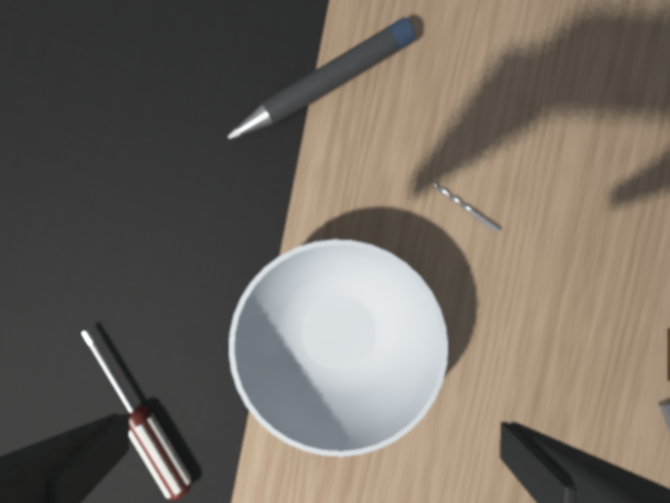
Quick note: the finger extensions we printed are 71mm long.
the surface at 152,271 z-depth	305mm
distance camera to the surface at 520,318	302mm
